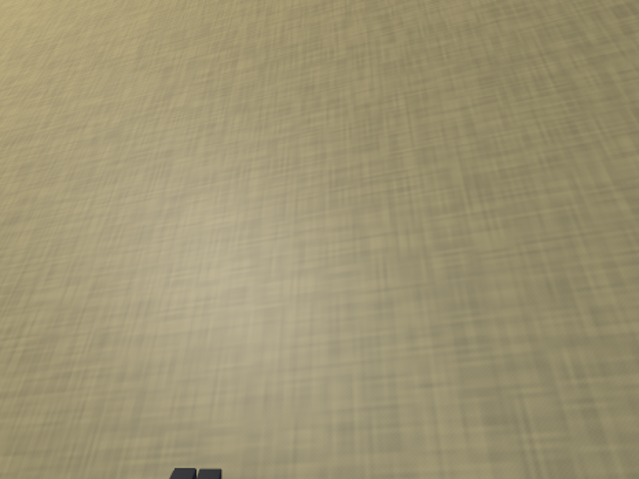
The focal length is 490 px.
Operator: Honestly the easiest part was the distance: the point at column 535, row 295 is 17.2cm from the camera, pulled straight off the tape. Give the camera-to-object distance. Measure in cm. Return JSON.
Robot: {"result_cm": 17.2}
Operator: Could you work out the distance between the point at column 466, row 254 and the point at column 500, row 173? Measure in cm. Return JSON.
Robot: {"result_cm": 4.3}
